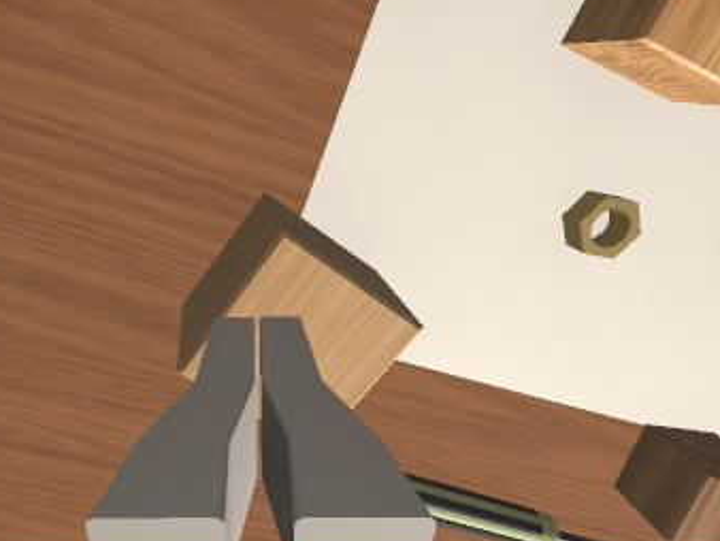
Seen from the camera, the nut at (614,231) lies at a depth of 7 inches.
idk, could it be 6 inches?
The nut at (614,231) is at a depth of 7 inches.
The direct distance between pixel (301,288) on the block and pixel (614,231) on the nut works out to 4 inches.
